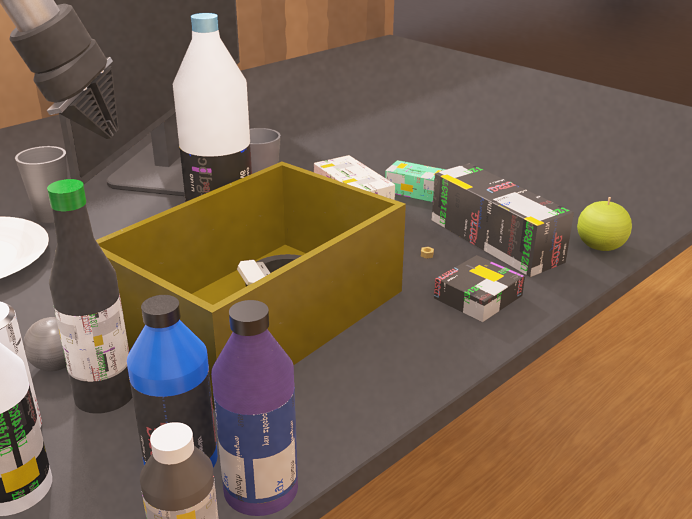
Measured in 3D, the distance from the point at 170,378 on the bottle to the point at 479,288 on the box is 42 cm.
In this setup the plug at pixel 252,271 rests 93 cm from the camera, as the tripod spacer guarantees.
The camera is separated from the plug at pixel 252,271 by 93 cm.
